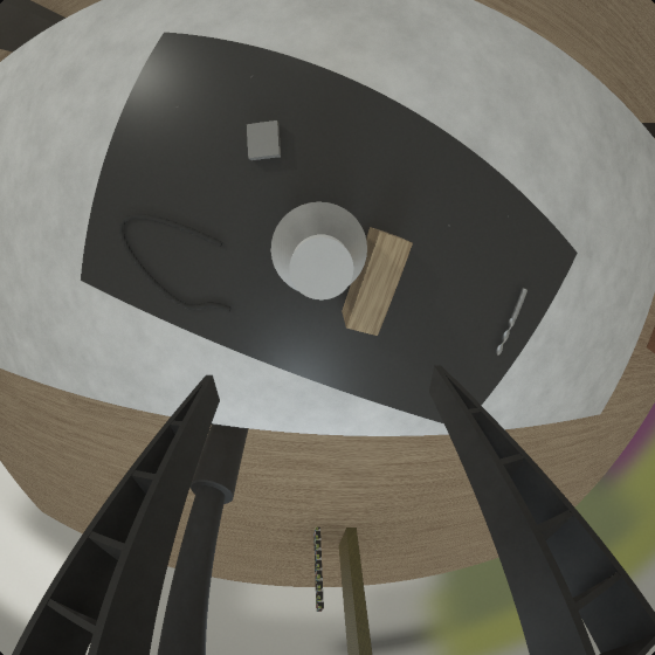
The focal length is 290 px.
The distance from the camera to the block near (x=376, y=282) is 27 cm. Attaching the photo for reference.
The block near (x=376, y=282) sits 27 cm from the camera.
